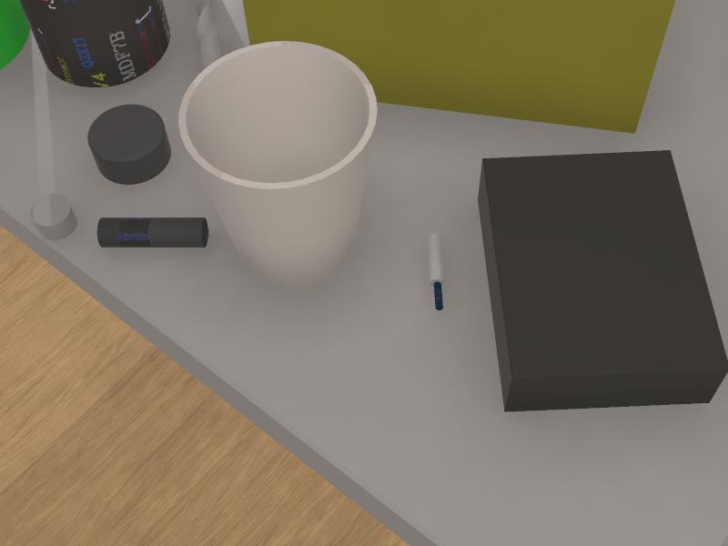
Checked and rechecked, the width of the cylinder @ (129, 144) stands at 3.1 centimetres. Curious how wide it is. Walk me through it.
Actual size = 3.1 cm (from the question)
There's nothing to calculate: the width is 3.1 cm.
